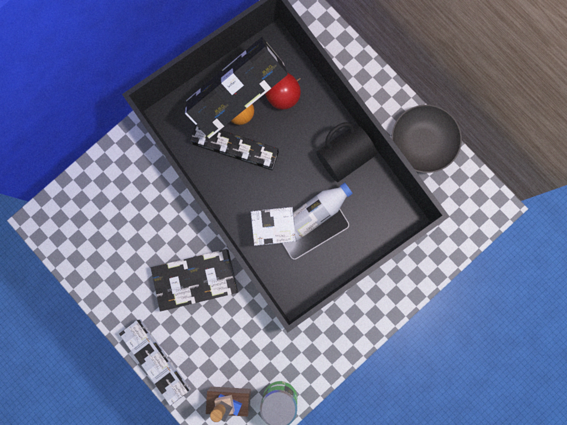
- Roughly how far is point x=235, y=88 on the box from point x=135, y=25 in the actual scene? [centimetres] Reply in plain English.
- As the crow flies, point x=235, y=88 on the box to point x=135, y=25 is 32 cm.
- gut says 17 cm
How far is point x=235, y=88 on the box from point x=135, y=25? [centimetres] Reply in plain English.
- The vector from point x=235, y=88 on the box to point x=135, y=25 has a length of 32 cm.
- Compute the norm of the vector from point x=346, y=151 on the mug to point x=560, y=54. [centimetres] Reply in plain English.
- The vector from point x=346, y=151 on the mug to point x=560, y=54 has a length of 44 cm.
